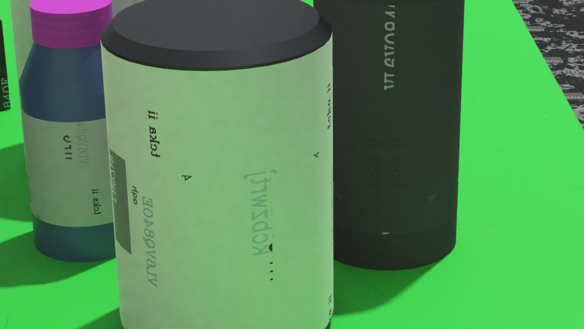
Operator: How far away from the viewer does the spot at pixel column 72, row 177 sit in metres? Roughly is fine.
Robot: Approx. 0.52 meters.
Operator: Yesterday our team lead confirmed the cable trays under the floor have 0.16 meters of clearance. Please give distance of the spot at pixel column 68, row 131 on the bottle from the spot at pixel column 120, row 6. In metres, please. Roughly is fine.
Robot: Approx. 0.07 meters.
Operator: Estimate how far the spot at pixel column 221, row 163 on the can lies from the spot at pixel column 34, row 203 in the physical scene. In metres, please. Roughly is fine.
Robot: Approx. 0.13 meters.
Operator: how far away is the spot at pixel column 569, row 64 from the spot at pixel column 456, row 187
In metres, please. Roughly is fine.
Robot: Approx. 3.1 meters.
